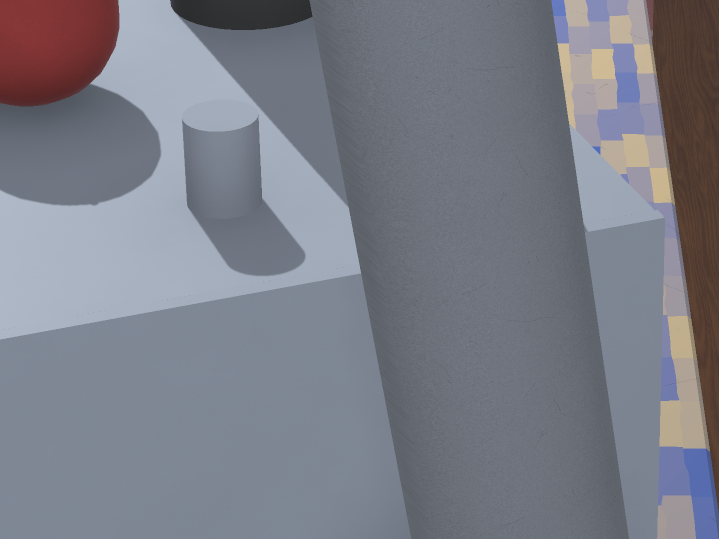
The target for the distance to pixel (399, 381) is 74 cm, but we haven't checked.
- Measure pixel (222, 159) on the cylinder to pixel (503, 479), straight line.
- 15.9 cm
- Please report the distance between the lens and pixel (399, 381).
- Roughly 86.3 cm from the viewpoint.
